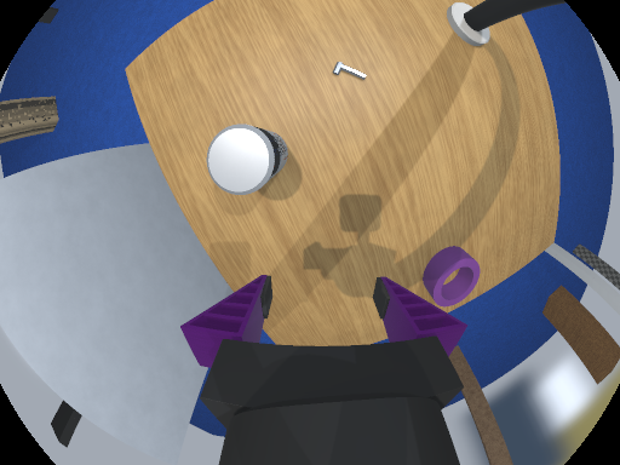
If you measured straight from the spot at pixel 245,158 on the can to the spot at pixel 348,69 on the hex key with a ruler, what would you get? About 19.8 centimeters.
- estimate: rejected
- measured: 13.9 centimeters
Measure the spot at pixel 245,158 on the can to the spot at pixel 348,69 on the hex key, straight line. 13.9 centimeters.
